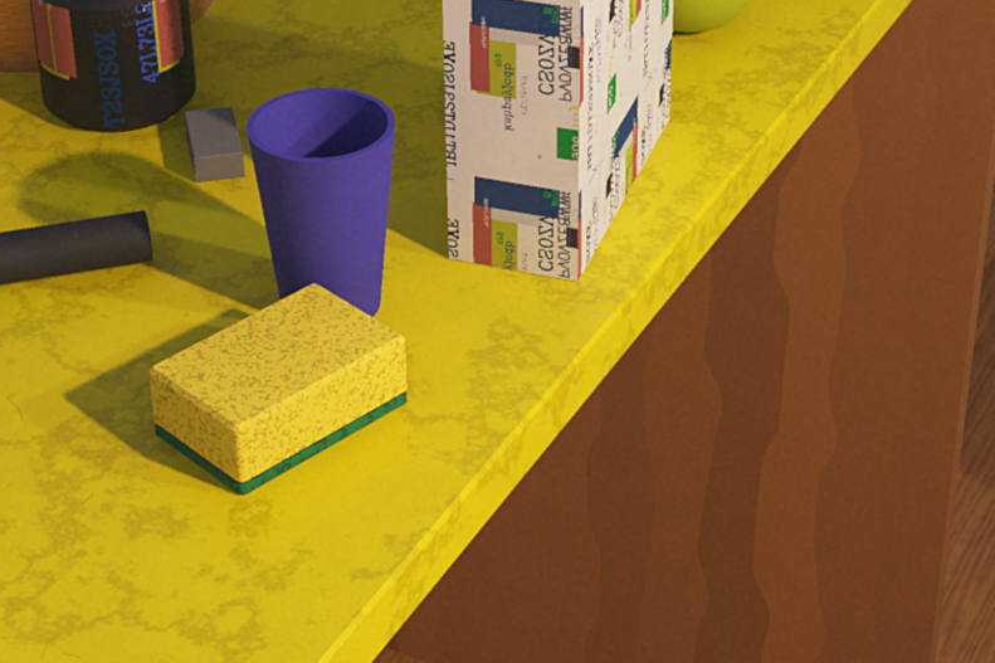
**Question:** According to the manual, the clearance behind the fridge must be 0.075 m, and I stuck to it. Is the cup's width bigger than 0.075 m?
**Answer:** No

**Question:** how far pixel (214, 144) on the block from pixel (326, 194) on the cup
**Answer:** 0.183 m

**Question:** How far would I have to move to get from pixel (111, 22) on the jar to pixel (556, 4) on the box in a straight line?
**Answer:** 0.275 m

